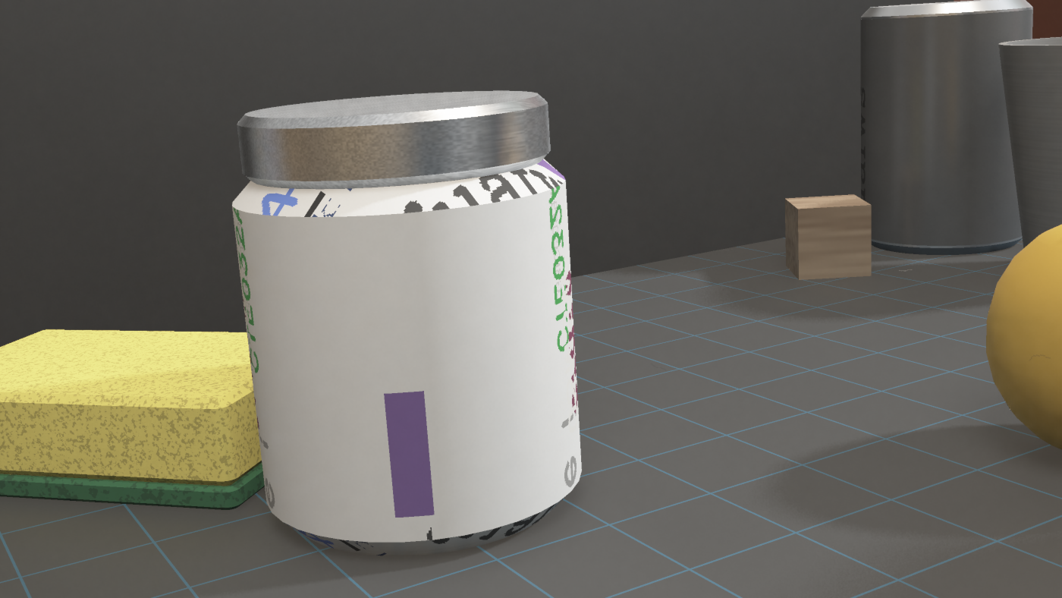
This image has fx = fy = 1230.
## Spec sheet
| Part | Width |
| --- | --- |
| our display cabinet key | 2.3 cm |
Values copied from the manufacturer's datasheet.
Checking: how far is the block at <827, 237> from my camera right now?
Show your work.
Actual span ≈ 3.5 cm
Edges: (786, 238), (870, 236)
Span in pixels = √((870 - 786)² + (238 - 236)²) = 84 px
Depth = focal length · actual span / span in pixels = 1230 · 3.5 / 84 = 51.2 cm
